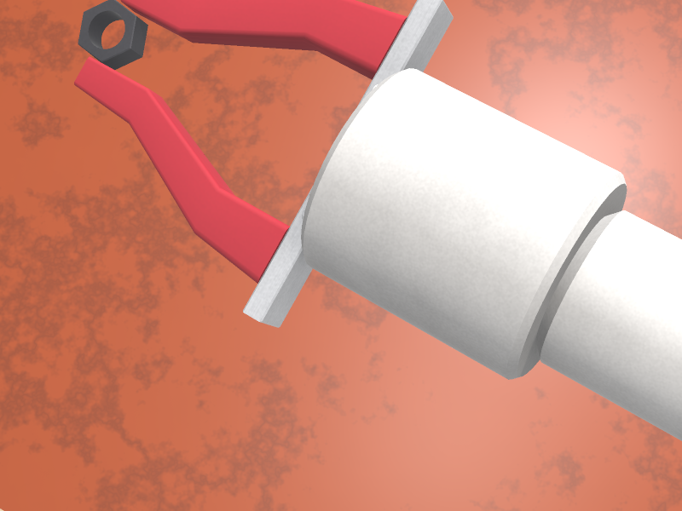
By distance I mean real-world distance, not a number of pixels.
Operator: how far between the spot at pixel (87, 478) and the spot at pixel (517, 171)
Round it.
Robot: I'd say 136cm.
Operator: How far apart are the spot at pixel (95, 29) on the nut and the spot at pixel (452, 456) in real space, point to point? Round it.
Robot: Roughly 128cm in a straight line.
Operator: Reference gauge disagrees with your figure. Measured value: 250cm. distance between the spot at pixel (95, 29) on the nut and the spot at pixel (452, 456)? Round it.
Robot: Straight line: 250cm.
